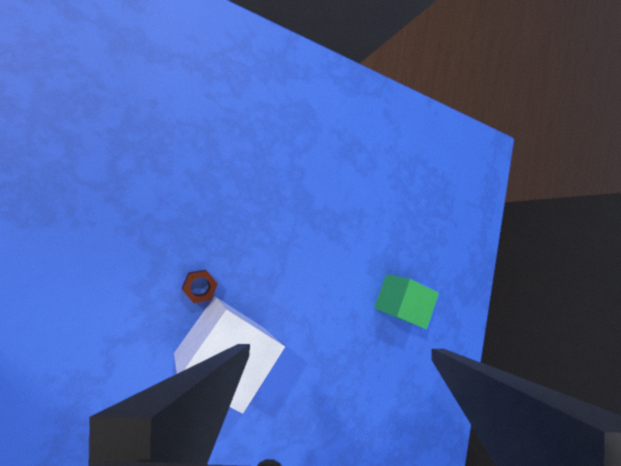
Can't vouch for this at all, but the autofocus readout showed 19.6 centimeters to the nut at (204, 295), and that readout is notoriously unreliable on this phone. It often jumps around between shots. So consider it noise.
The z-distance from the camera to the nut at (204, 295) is 22.3 centimeters.
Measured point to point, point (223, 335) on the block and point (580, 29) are 263.7 centimeters apart.
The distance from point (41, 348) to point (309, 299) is 16.7 centimeters.
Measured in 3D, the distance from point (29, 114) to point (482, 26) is 195.3 centimeters.
